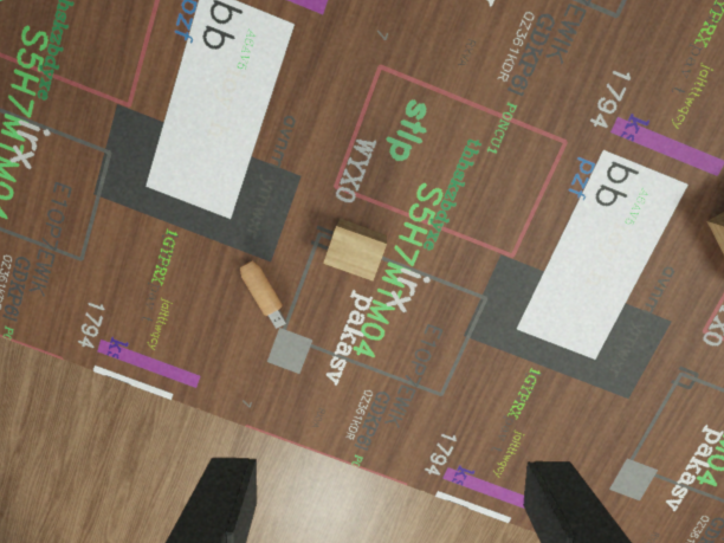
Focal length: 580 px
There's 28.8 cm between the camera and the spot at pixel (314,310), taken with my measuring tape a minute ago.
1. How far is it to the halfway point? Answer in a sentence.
Going by the figure you gave, it's 14.4 cm.
